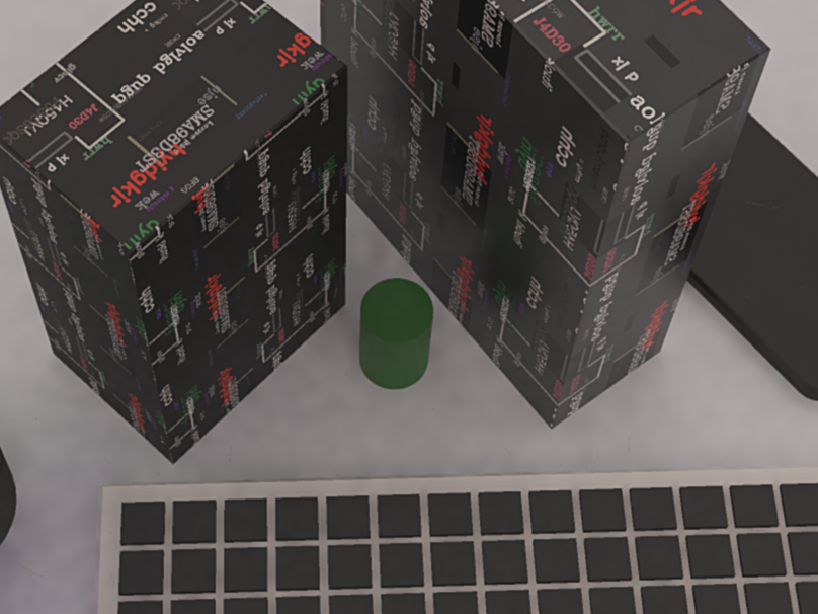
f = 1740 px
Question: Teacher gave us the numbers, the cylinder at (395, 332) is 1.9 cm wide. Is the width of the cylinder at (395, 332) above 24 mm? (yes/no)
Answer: no

